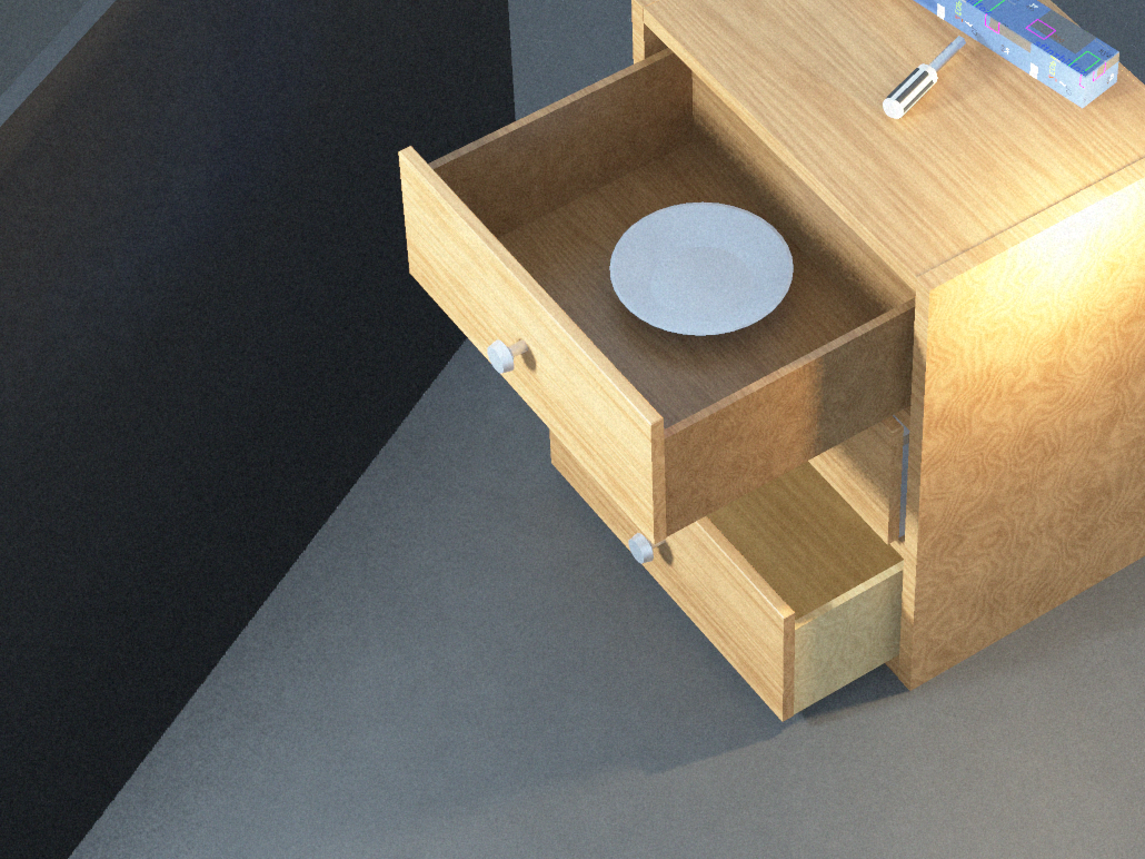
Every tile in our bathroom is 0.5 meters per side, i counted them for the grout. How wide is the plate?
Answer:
0.15 meters
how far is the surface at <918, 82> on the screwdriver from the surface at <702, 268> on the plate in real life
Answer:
0.26 meters
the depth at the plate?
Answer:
3.36 meters
